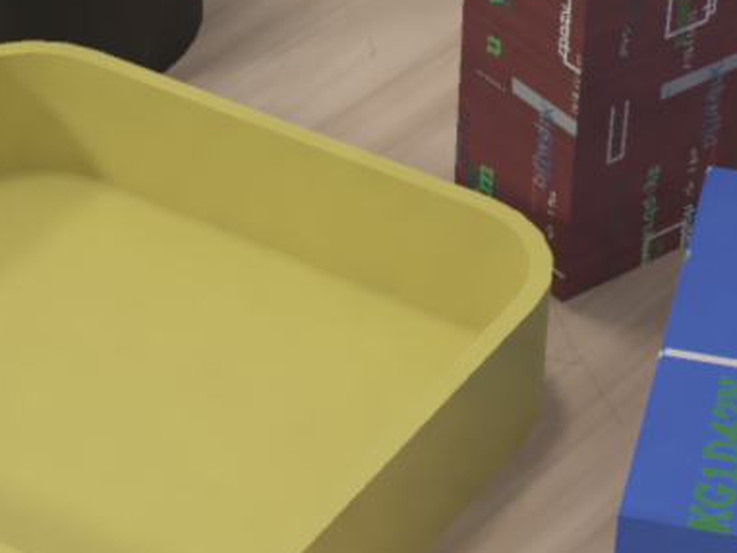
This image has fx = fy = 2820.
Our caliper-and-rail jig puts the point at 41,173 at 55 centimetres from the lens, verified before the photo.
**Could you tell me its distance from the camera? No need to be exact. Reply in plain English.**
No need to estimate: it's 55 centimetres.

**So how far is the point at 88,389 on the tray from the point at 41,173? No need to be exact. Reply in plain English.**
7 centimetres

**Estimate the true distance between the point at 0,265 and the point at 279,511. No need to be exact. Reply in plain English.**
Straight line: 9 centimetres.

